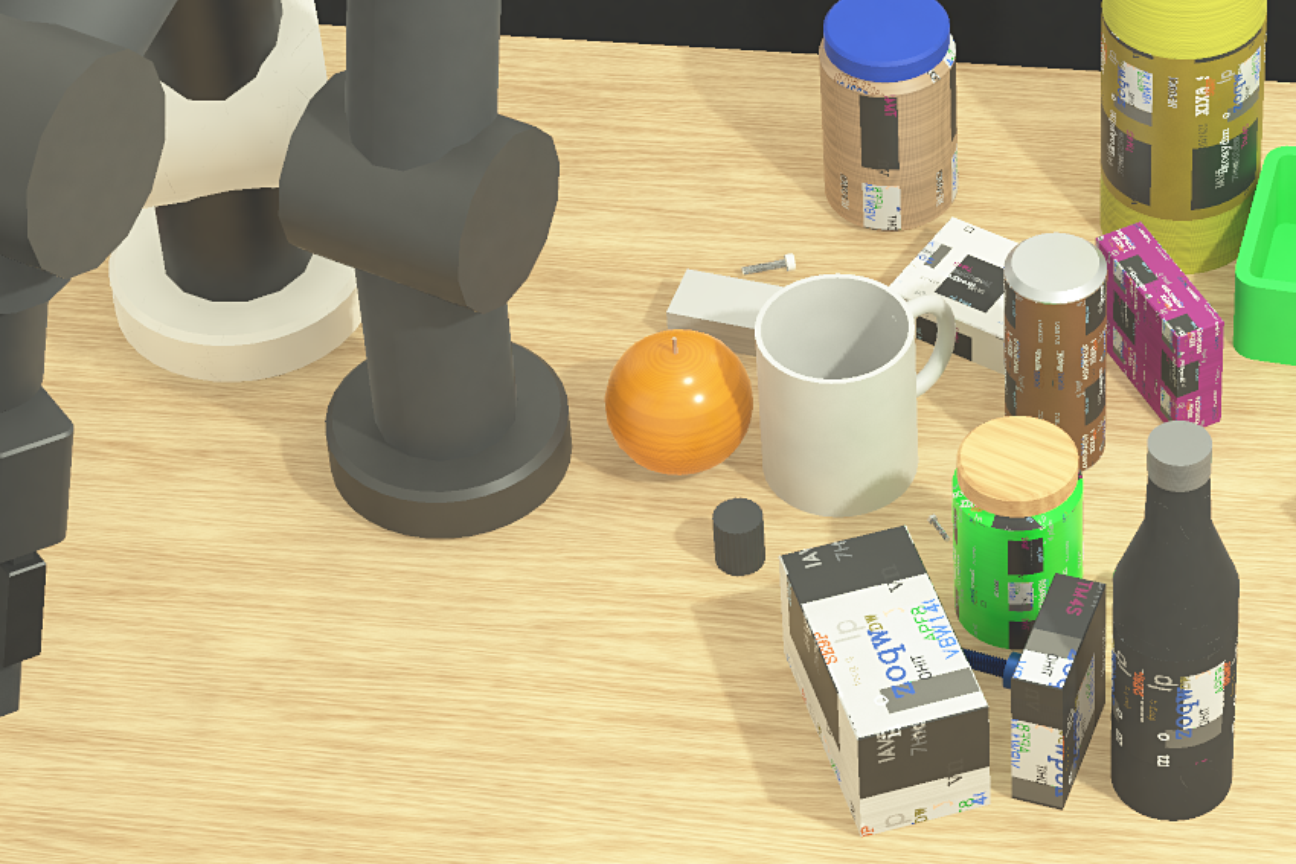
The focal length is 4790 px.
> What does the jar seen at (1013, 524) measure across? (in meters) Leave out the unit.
0.06
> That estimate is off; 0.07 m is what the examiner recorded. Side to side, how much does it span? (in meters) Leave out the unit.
0.07
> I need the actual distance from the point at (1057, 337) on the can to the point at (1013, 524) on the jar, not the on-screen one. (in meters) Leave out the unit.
0.14
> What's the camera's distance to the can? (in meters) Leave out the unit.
2.69
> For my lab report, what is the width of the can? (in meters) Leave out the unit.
0.06
